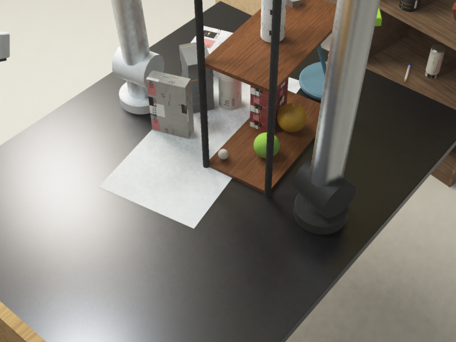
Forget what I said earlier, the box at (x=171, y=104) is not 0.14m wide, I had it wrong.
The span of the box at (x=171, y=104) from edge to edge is 0.11m.
